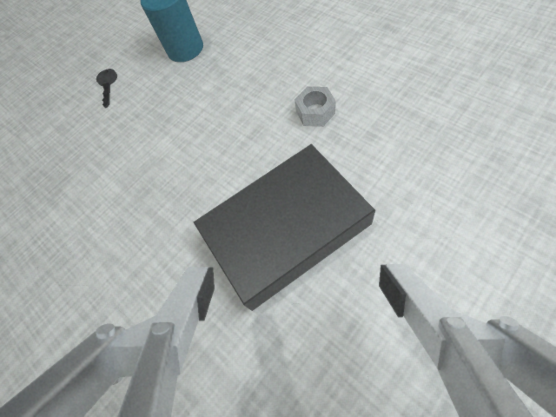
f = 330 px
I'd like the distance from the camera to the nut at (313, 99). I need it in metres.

0.246 m

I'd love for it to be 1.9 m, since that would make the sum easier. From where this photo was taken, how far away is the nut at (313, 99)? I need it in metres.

0.246 m

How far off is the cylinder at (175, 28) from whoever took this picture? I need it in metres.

0.266 m

